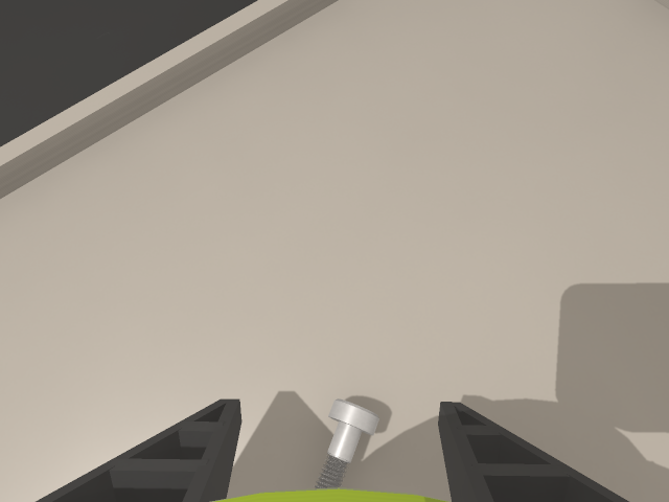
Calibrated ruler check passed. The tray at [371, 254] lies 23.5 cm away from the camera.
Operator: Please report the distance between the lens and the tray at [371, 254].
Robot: 23.5 cm
